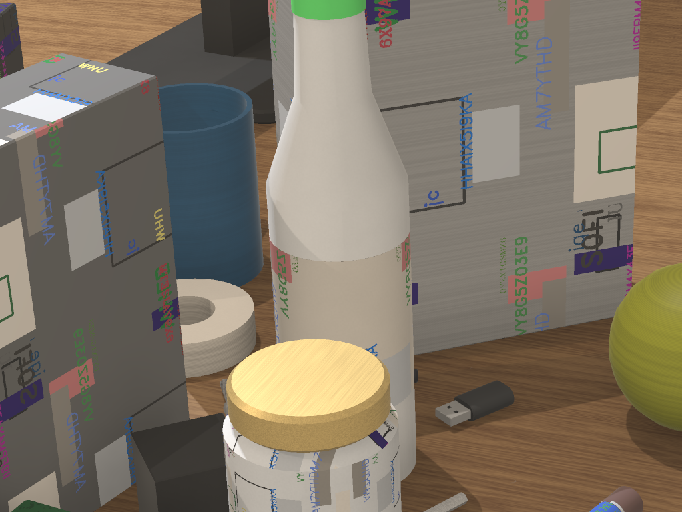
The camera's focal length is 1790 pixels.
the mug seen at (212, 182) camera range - 37 inches.
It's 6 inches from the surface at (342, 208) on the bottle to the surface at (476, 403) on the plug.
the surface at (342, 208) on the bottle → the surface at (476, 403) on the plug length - 6 inches.
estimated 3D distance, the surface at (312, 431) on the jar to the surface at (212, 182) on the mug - 13 inches.
